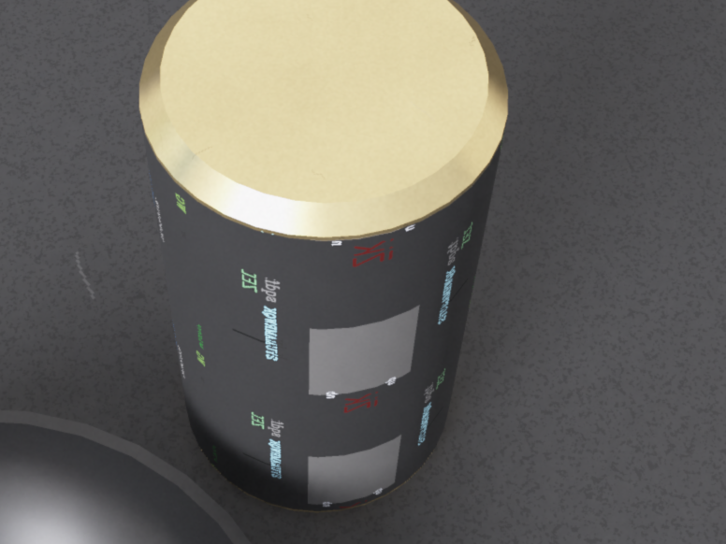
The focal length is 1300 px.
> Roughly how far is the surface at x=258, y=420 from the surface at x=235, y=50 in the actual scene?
A string stretched from the surface at x=258, y=420 to the surface at x=235, y=50 would measure 8.3 centimeters.
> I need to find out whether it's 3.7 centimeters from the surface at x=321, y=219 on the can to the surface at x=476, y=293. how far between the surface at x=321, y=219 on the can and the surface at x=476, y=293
From the surface at x=321, y=219 on the can to the surface at x=476, y=293 it is 14.2 centimeters.
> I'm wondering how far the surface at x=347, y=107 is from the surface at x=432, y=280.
The segment joining the surface at x=432, y=280 and the surface at x=347, y=107 has a length of 3.7 centimeters.
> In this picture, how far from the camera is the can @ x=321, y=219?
The depth of the can @ x=321, y=219 is 21.4 centimeters.
